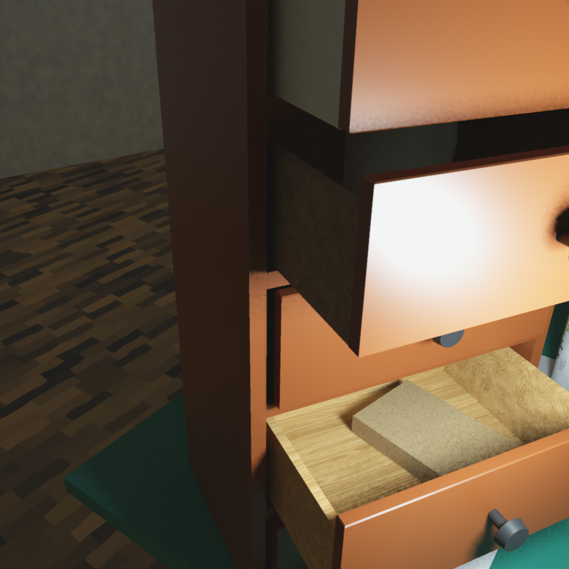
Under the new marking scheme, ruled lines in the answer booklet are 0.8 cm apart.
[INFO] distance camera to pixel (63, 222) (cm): 325.2
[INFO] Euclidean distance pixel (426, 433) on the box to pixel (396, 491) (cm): 6.9
